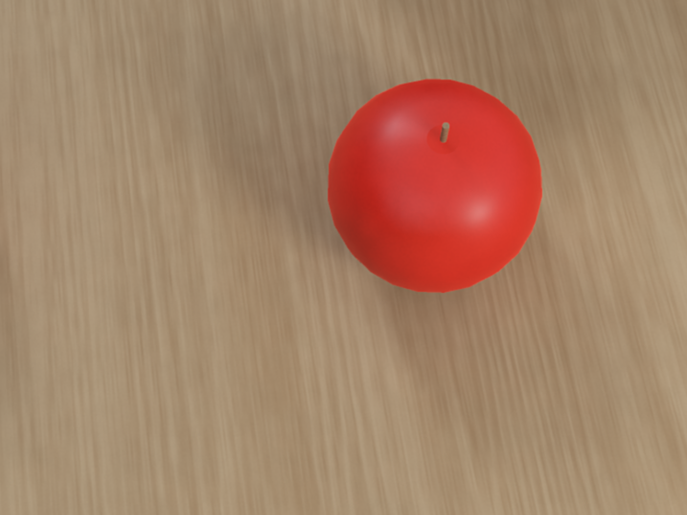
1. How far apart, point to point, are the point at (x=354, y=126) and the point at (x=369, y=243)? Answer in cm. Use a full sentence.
As the crow flies, the point at (x=354, y=126) to the point at (x=369, y=243) is 4.4 cm.
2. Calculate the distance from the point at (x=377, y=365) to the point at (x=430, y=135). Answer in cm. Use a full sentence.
From the point at (x=377, y=365) to the point at (x=430, y=135) it is 9.8 cm.
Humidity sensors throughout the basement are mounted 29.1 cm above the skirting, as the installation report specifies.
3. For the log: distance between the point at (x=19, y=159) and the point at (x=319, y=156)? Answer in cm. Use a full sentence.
The 3D distance between the point at (x=19, y=159) and the point at (x=319, y=156) comes to 12.4 cm.
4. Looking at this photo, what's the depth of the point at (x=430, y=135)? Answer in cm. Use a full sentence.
Relative to the camera, the point at (x=430, y=135) sits at a depth of 43.9 cm.
